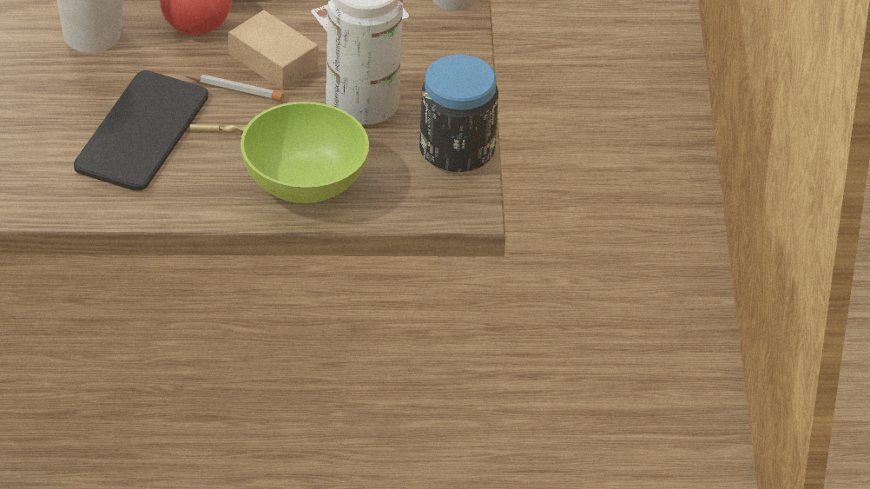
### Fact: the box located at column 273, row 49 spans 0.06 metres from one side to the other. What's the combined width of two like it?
It works out to 0.12 metres.

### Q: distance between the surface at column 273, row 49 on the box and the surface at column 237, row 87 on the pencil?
It comes to 0.05 metres.

